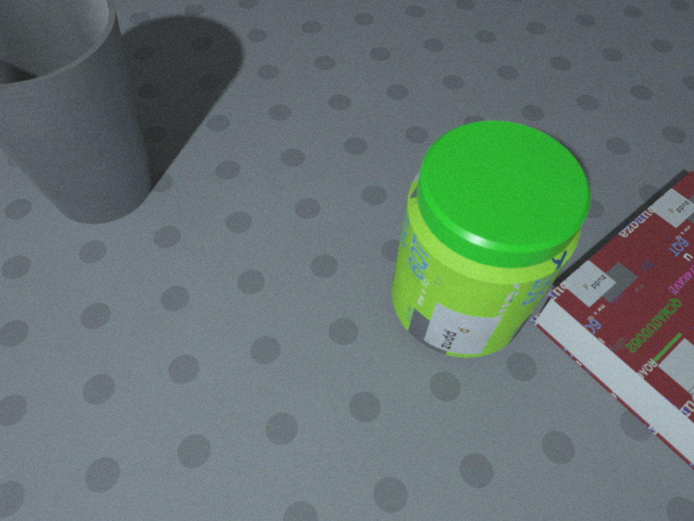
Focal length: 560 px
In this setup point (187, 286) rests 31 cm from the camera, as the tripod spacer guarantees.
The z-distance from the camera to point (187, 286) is 31 cm.
